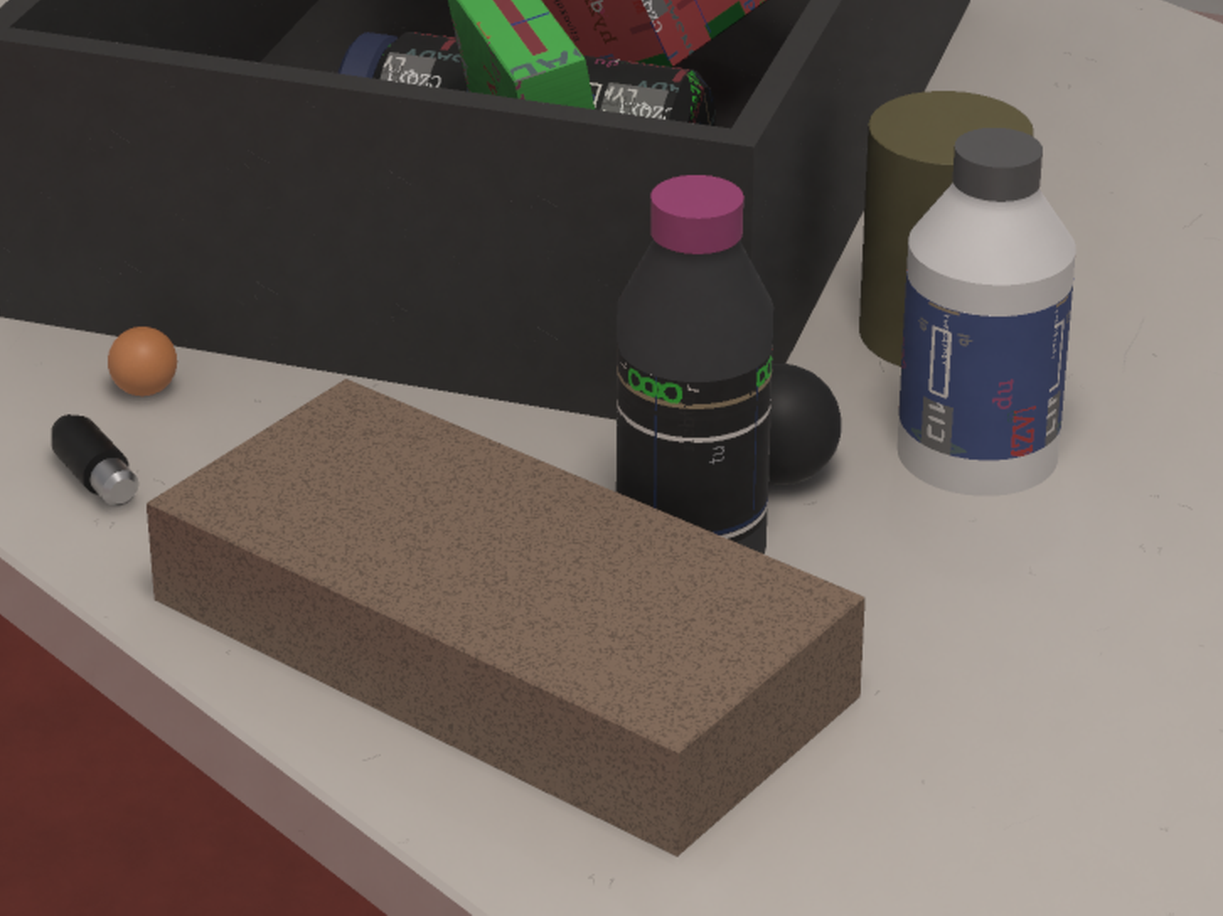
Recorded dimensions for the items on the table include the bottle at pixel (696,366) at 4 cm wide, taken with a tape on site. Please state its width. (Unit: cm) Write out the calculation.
Physical span ≈ 4.0 cm, as given
No estimate is needed, so the answer is 4.0 cm.
